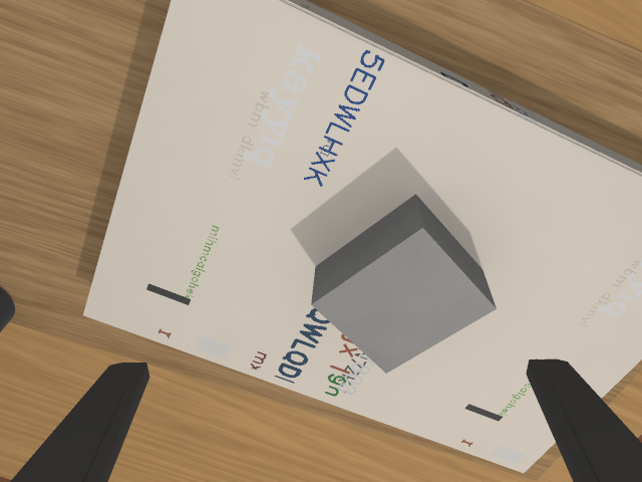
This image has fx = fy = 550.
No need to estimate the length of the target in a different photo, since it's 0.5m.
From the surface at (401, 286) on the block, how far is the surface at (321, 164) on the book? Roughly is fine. ~0.06m.
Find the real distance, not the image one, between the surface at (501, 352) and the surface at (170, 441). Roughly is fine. ~0.2m.
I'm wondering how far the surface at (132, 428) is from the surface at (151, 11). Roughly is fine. ~0.23m.
